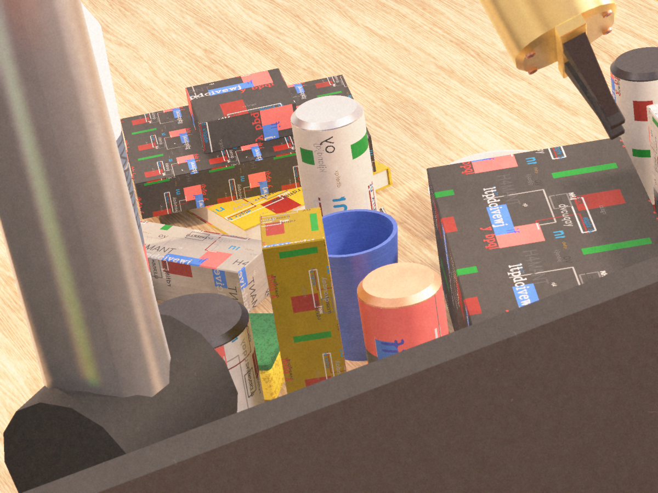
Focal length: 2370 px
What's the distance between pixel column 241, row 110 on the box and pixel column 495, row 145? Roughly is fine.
around 21 cm

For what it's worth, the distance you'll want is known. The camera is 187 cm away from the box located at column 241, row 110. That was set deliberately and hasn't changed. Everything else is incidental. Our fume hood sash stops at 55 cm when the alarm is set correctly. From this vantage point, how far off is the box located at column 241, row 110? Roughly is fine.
187 cm

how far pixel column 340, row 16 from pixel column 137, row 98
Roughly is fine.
around 22 cm

